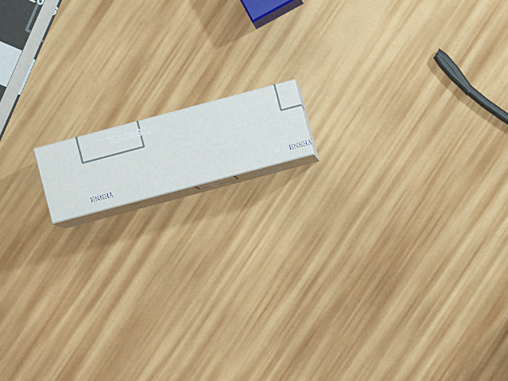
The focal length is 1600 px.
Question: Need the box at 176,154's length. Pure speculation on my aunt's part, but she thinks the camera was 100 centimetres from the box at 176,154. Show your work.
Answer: Depth ≈ 101.3 cm
Edge pixels: (43, 190), (308, 119)
Apparent span = √((308 - 43)² + (190 - 119)²) = 274 px
Real span = depth · apparent span / focal length = 101.3 · 274 / 1600 = 17.3 cm
